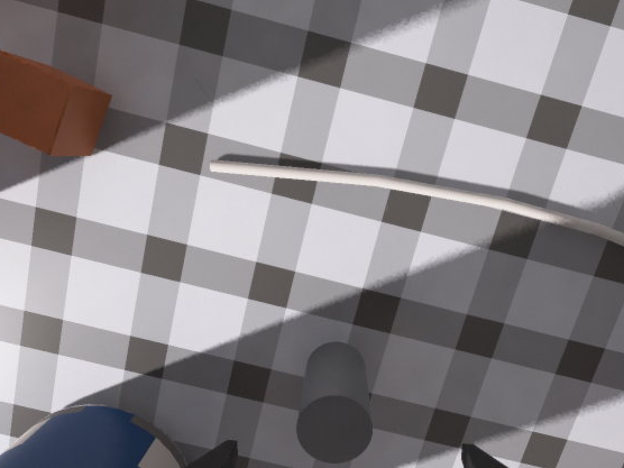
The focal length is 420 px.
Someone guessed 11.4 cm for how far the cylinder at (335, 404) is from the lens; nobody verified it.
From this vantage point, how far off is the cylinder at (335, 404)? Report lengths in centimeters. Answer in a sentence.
The camera sees the cylinder at (335, 404) at a depth of 12.7 cm.
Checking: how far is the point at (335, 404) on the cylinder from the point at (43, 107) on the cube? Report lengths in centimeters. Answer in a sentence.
Measured in 3D, the distance from the point at (335, 404) on the cylinder to the point at (43, 107) on the cube is 12.5 cm.
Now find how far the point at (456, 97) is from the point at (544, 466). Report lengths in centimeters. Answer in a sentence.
The straight-line distance between the point at (544, 466) and the point at (456, 97) is 15.3 cm.
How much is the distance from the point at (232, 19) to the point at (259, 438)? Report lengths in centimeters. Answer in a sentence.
Between the point at (232, 19) and the point at (259, 438), the distance is 15.9 cm.
